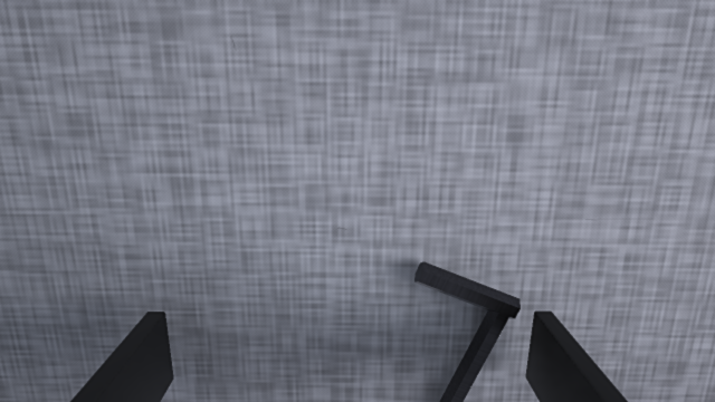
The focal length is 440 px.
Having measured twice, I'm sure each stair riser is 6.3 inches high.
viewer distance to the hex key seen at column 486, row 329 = 5.1 inches
